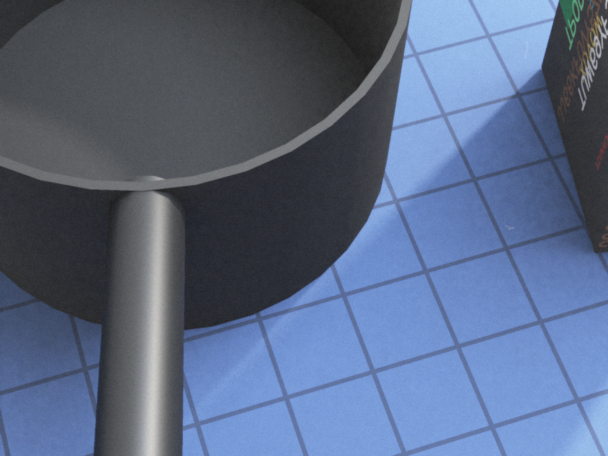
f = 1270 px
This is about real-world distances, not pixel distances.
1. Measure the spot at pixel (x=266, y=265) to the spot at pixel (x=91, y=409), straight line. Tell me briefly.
Estimated: 77 millimeters.
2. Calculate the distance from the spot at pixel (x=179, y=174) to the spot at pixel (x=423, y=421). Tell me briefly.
Roughly 129 millimeters.
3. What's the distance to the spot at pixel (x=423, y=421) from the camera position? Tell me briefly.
Maybe 423 millimeters.
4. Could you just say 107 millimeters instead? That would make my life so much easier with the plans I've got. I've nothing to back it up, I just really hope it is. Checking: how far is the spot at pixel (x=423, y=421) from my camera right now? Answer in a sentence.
Its depth is about 423 millimeters.
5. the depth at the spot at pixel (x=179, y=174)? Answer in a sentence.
The camera is 468 millimeters from the spot at pixel (x=179, y=174).
